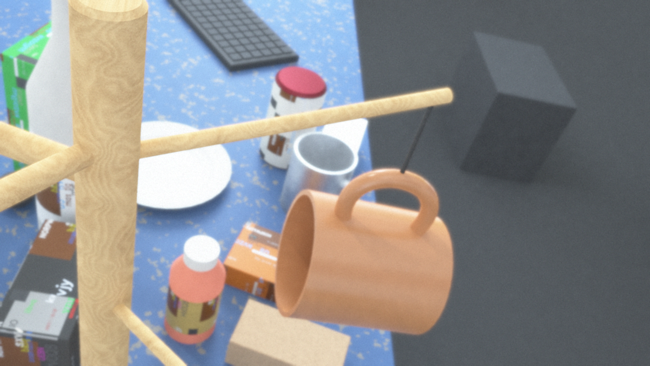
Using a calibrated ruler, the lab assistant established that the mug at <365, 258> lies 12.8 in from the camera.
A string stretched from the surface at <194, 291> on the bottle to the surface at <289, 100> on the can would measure 11.3 in.
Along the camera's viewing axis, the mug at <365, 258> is 12.8 in out.
